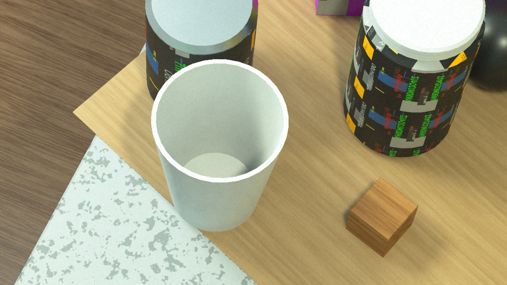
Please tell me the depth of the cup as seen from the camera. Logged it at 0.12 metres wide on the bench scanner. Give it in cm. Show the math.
Actual size ≈ 12.0 cm (from the question)
Edges: (151, 114), (272, 169)
Apparent size = √((272 - 151)² + (169 - 114)²) = 133 px
Focal length ≈ 1620 px
Depth = focal length · actual size / apparent size = 1620 · 12.0 / 133 = 146.2 cm
